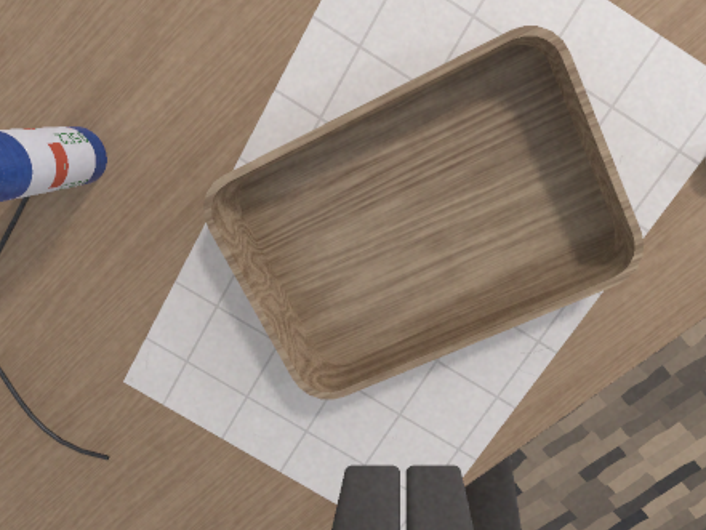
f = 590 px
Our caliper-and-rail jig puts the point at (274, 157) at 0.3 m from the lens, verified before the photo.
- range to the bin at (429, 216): 0.334 m.
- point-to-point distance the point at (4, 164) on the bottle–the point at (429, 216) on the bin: 0.21 m.
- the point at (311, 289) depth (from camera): 0.358 m.
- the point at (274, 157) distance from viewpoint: 0.3 m.
